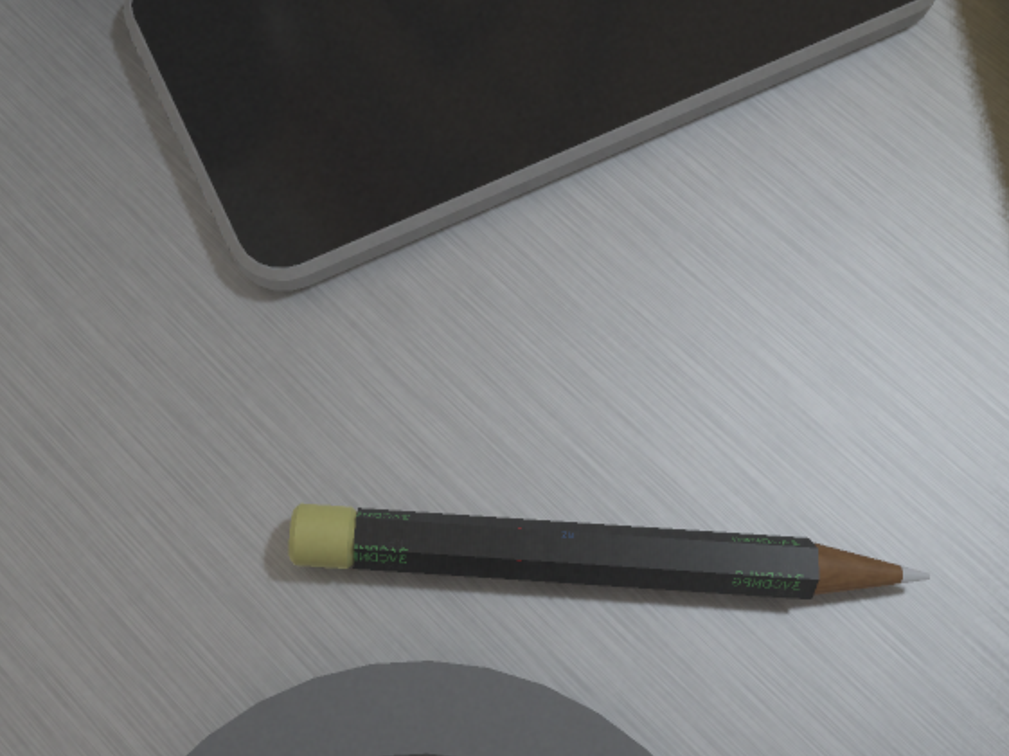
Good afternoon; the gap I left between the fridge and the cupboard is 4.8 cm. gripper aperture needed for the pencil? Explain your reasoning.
Depth ≈ 21.2 cm
Edges: (607, 586), (611, 525)
Apparent span = sqrt((611 - 607)^2 + (586 - 525)^2) = 61 px
Focal length ≈ 1240 px
Physical span = depth * apparent span / focal length = 21.2 * 61 / 1240 = 1.0 cm
